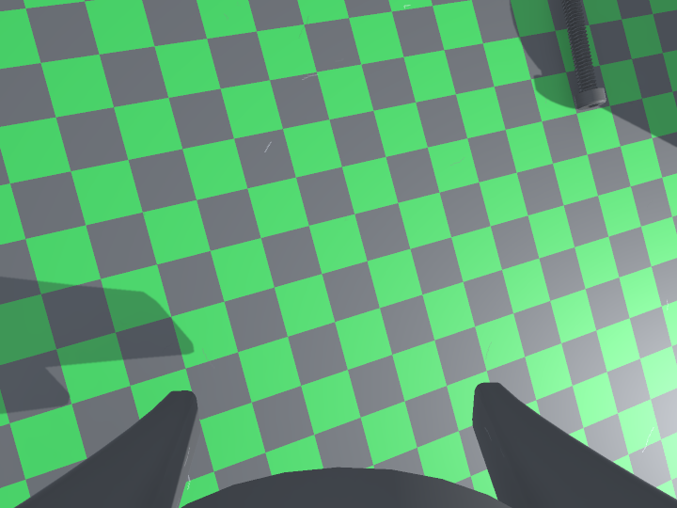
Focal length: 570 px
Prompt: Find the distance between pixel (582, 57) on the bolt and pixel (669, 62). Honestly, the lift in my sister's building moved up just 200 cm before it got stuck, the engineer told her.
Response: About 4.4 cm.

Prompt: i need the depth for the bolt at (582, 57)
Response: 18.8 cm.

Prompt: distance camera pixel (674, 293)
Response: 20.2 cm or so.

